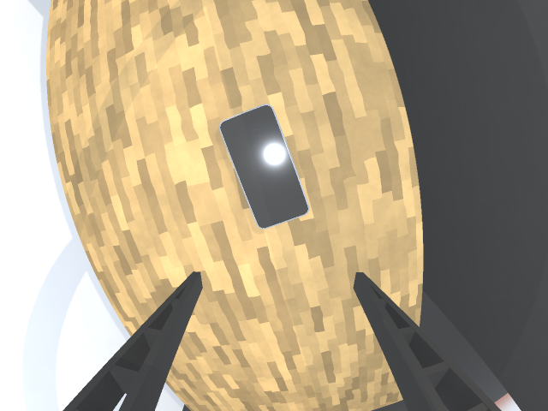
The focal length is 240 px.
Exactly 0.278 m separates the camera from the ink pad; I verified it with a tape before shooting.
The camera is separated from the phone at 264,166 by 0.31 m.
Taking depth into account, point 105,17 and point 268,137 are 0.382 m apart.
